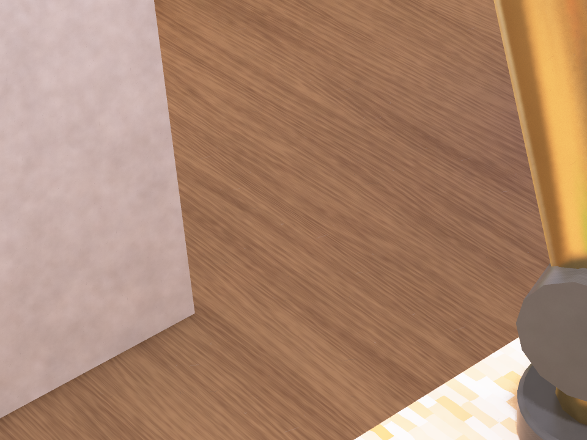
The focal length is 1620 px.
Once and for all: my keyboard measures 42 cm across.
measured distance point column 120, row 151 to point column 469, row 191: 76.9 cm
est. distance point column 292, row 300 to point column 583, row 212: 172 cm
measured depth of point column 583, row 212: 102 cm
